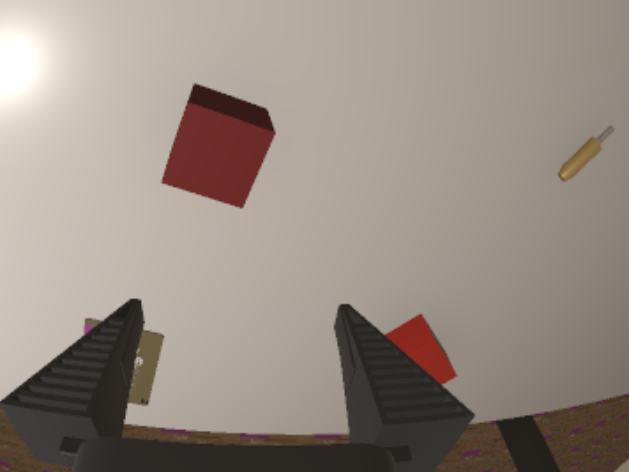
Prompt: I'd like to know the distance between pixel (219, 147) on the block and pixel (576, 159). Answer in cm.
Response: 22.1cm

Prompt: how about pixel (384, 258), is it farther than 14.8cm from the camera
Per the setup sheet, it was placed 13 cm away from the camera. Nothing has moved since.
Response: Nope

